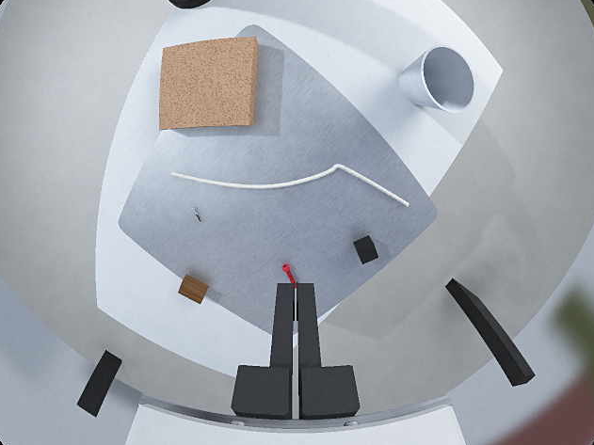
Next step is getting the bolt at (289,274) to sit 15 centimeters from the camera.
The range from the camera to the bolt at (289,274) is 38 centimeters.
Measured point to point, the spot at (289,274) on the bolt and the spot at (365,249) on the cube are 13 centimeters apart.
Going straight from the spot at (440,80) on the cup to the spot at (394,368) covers 273 centimeters.
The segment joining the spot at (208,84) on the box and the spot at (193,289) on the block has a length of 33 centimeters.
